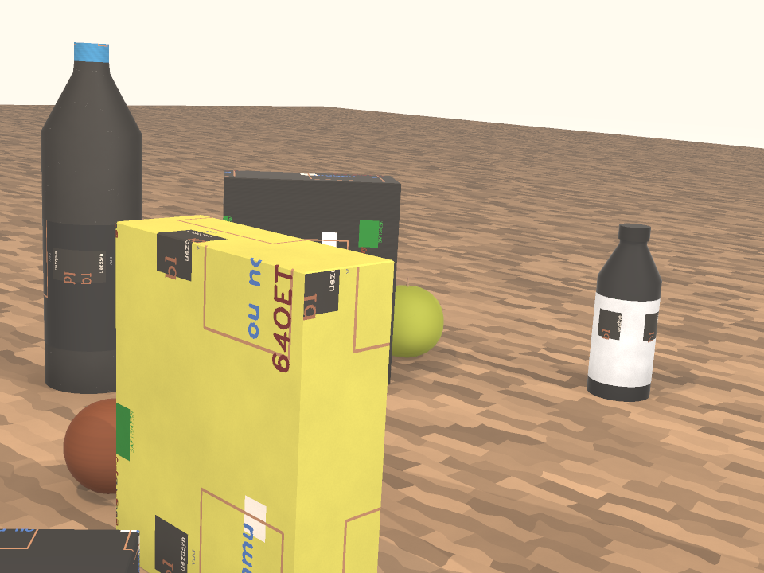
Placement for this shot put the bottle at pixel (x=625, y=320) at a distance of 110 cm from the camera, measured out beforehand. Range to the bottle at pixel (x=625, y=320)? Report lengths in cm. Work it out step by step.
Distance from the camera: about 110.0 cm, as given
There's nothing to calculate: the depth is 110.0 cm.
